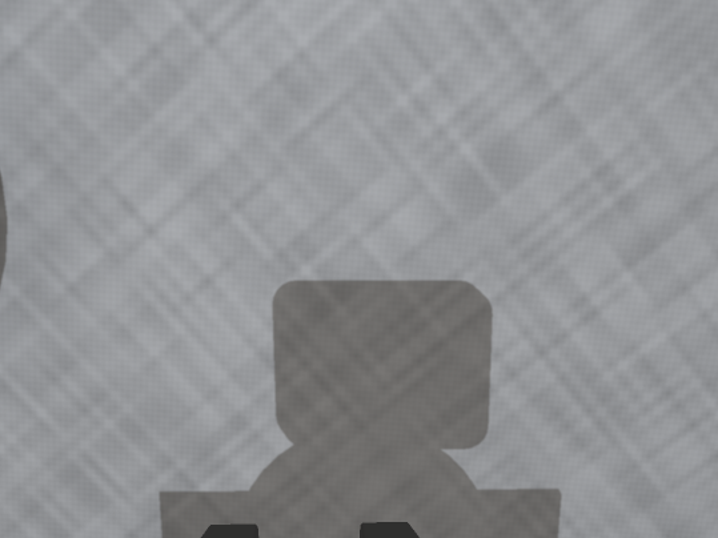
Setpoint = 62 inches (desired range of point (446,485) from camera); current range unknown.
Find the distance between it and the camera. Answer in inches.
6.1 inches
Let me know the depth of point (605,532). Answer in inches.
6.3 inches
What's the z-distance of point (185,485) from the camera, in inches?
6 inches
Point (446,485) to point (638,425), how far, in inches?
2 inches
